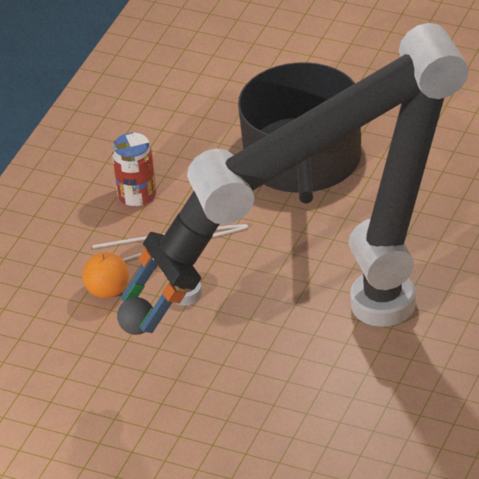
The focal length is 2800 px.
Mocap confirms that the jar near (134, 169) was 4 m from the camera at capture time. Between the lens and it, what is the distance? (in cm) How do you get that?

Distance from the camera ≈ 400.0 cm (your figure)
Answer: 400.0 cm
